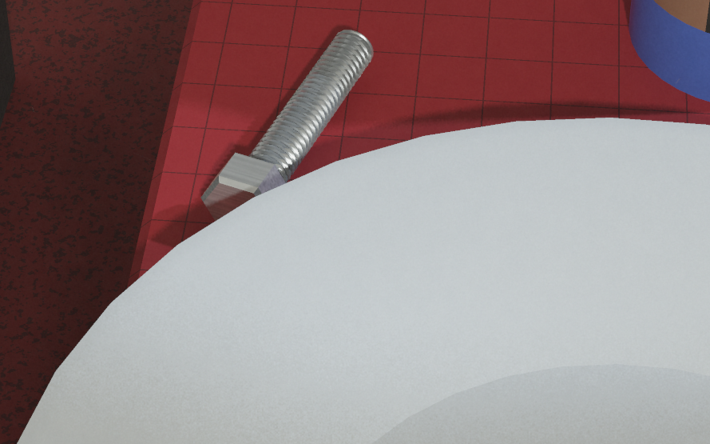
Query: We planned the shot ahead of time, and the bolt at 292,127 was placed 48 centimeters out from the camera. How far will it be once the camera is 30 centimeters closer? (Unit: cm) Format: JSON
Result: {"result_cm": 18}
